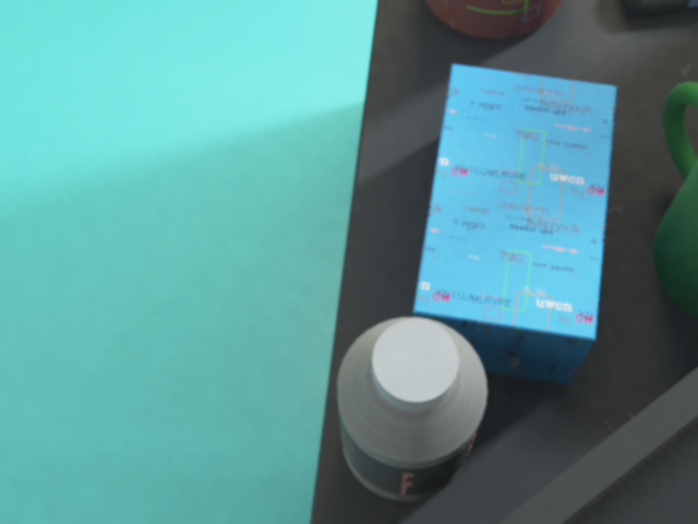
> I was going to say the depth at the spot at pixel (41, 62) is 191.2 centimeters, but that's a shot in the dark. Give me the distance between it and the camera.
It's roughly 138.7 centimeters from the lens.
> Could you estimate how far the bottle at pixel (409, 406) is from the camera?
Depth: 37.3 centimeters.
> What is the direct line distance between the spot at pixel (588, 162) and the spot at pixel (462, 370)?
It's about 12.2 centimeters.
